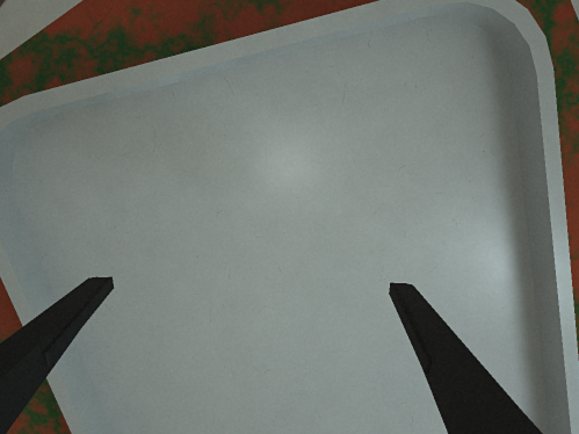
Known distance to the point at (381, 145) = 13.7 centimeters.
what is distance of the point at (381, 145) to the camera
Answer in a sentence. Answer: The point at (381, 145) has a depth from the camera of 13.7 centimeters.
